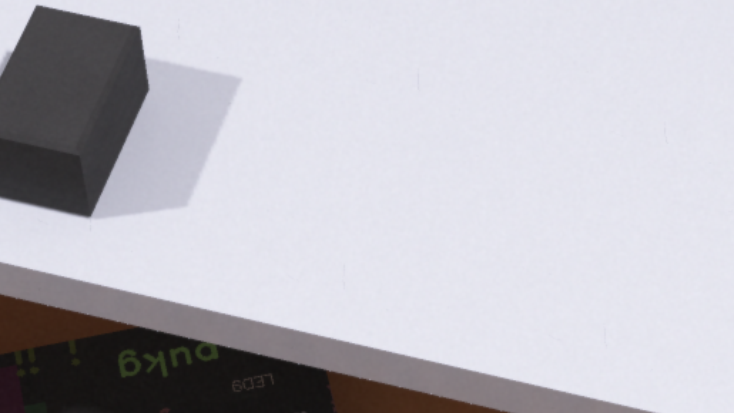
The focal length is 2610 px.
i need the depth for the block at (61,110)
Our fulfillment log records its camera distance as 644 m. Roughly 644 millimeters. The 644 m figure must have the wrong number or unit.
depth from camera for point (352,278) Close to 643 millimeters.
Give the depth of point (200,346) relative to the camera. I'd say 803 millimeters.
